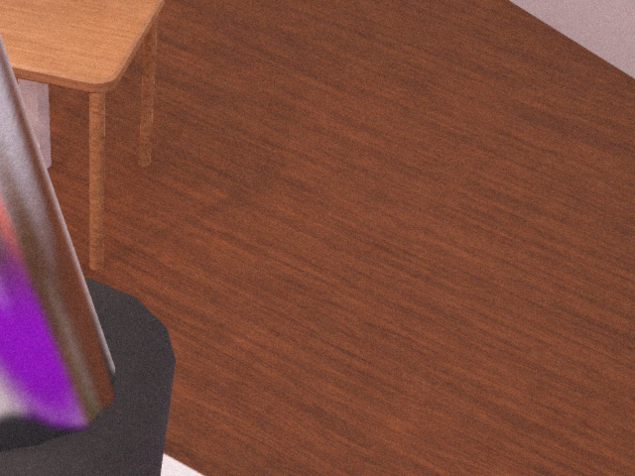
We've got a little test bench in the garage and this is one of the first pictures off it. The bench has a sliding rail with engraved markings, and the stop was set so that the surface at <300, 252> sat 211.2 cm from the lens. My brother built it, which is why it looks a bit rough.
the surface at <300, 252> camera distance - 211.2 cm
